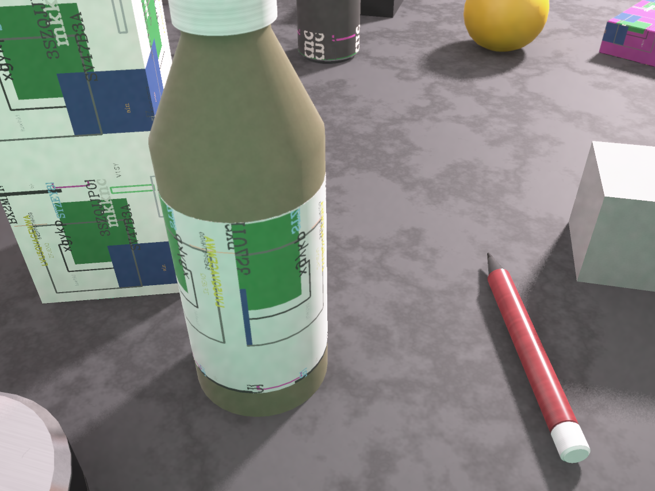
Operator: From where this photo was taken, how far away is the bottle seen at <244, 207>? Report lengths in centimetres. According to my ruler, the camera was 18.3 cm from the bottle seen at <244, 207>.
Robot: 18.3
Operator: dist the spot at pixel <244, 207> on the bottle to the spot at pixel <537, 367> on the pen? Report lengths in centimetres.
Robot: 14.4
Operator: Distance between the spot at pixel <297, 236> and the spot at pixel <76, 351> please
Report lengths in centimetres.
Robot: 13.6
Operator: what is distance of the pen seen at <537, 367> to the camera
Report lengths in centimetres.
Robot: 25.2
